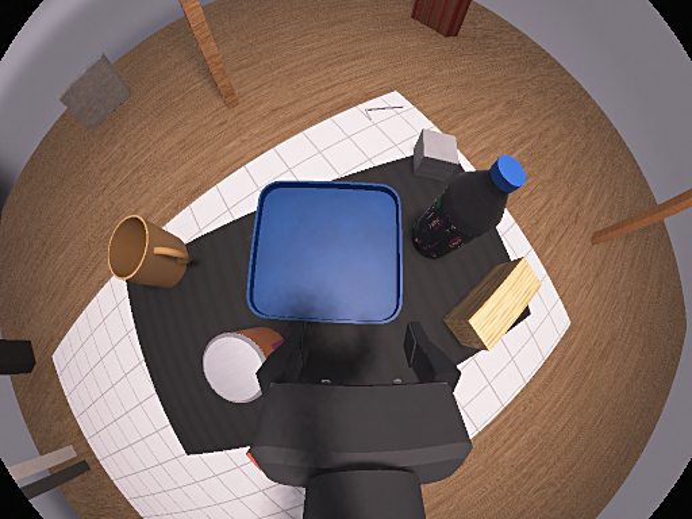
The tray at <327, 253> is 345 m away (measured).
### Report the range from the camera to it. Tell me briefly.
About 345 millimetres, going by the photo. Is 345 m a typo?

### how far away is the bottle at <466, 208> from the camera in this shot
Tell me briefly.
208 millimetres.

